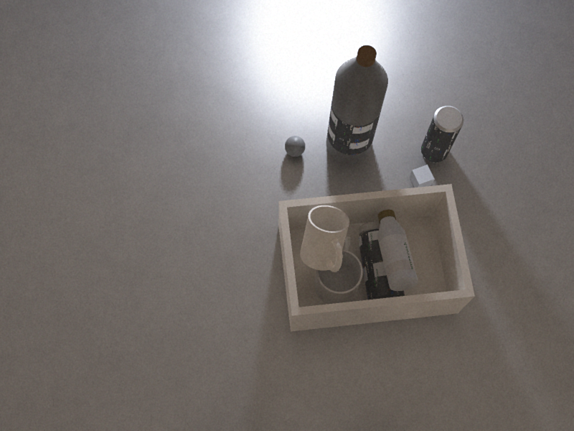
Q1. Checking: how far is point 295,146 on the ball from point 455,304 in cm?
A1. 41.3

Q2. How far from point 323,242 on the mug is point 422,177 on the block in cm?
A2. 29.8

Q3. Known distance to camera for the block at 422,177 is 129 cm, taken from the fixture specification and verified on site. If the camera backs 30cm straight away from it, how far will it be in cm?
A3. 159

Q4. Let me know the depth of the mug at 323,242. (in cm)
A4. 110.6

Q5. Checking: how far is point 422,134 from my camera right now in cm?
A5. 135.3

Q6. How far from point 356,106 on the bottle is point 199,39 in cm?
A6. 43.1

